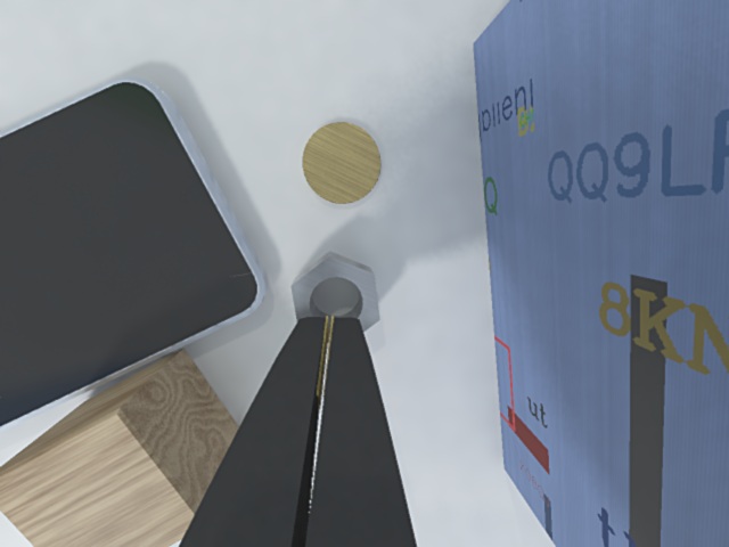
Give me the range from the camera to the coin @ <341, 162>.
11.2 centimeters.
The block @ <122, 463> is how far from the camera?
8.4 centimeters.
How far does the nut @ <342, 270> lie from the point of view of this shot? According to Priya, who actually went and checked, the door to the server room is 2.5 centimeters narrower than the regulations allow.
10.6 centimeters.
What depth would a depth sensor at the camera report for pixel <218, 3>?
10.2 centimeters.
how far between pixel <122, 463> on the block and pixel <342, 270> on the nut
7.3 centimeters.
